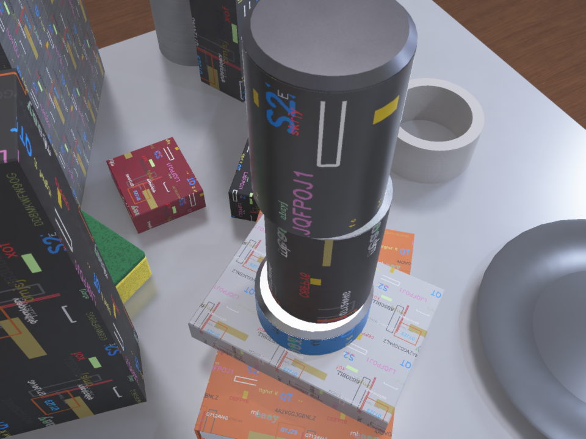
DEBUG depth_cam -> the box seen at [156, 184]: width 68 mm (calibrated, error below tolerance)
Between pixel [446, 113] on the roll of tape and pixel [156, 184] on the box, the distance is 301 mm.
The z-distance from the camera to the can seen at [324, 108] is 245 mm.
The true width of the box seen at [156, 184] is 68 mm.
